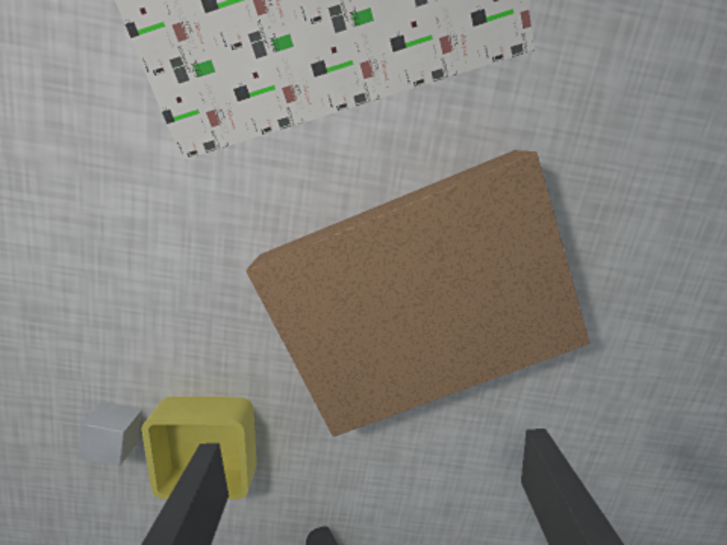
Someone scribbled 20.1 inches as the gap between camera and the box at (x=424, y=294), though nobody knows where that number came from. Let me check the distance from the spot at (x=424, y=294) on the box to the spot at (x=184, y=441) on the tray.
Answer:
11.5 inches
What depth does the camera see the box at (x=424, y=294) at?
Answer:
13.4 inches
